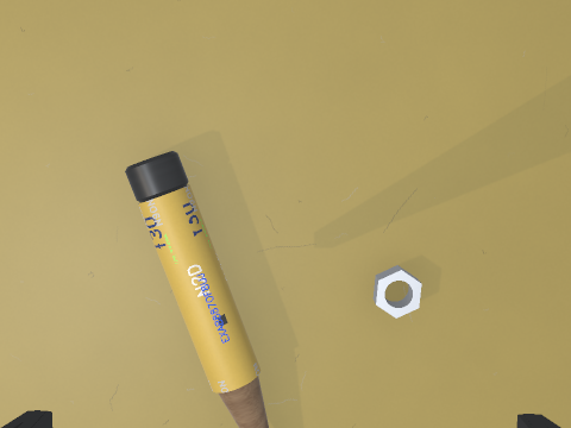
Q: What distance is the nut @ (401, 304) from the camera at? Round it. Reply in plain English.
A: About 18 centimeters from the camera.
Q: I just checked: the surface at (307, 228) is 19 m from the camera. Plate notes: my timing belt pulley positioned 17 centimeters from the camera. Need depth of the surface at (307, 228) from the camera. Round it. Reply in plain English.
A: It looks closer to 19 centimeters, so I'd double-check that 19 m.
